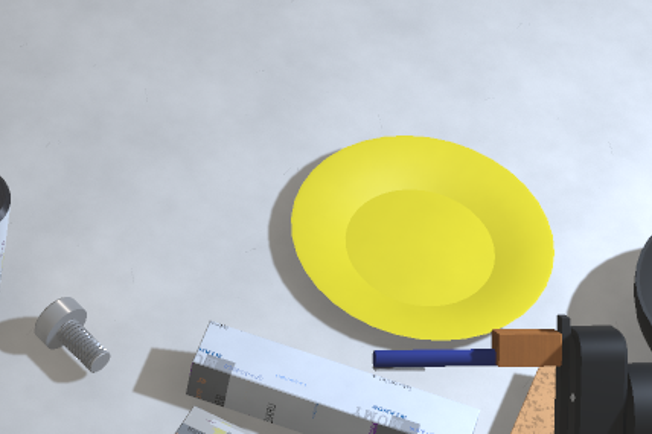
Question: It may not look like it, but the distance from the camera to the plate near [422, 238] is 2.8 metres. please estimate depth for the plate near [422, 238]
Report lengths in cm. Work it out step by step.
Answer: Distance = 280.0 cm (from the question)
There's nothing to calculate: the depth is 280.0 cm.
